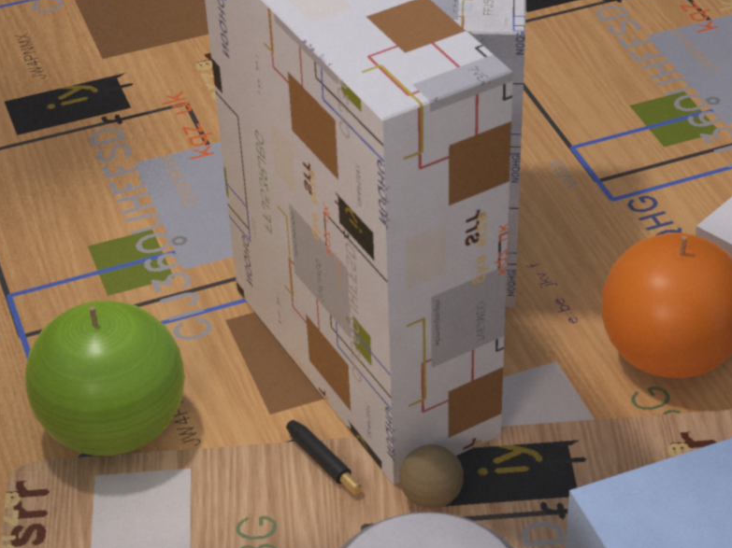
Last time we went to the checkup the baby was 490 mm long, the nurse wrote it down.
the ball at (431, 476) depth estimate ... 752 mm
